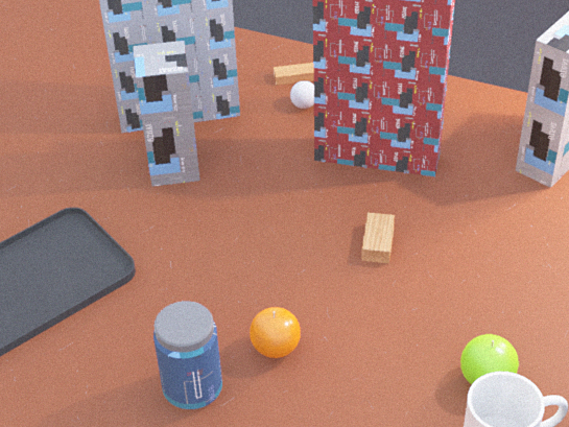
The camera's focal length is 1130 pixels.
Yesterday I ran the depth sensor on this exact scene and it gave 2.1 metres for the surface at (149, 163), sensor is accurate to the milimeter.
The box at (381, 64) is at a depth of 2 metres.
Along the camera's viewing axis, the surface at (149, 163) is 2.1 metres out.
